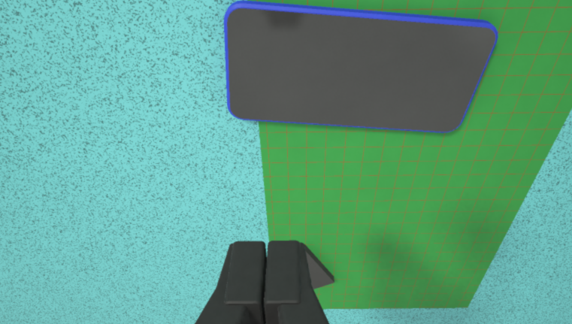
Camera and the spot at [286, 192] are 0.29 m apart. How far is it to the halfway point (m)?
That would be 0.145 m.
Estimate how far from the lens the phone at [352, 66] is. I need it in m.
Depth: 0.214 m.
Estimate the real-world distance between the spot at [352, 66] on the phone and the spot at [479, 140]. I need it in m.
0.11 m
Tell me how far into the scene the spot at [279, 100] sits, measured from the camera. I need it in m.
0.229 m from the camera.
